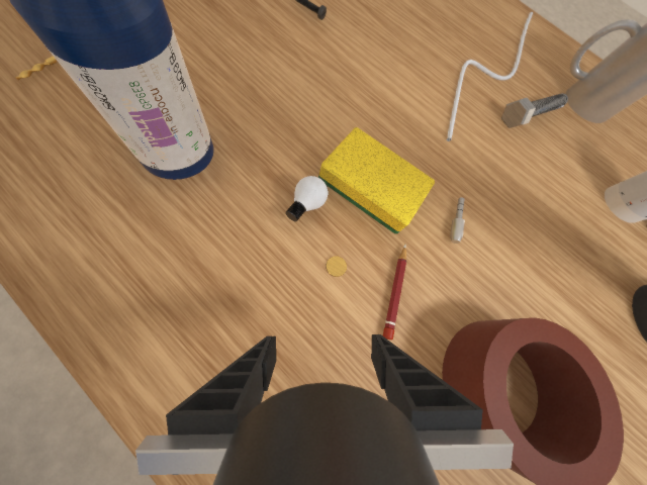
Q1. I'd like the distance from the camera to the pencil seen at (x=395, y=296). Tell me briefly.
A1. The pencil seen at (x=395, y=296) sits about 227 millimetres away.

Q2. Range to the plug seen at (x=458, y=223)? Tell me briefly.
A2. Close to 262 millimetres.

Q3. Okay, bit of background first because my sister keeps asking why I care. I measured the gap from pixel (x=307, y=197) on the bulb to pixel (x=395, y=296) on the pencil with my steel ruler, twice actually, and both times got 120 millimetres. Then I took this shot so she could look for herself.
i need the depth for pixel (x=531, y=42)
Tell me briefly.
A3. 429 millimetres from the camera.

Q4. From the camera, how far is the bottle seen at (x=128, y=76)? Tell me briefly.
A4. That's 146 millimetres.

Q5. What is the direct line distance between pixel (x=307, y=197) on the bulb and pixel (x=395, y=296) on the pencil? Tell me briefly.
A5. 120 millimetres

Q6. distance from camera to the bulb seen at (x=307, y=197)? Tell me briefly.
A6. It's 226 millimetres away.

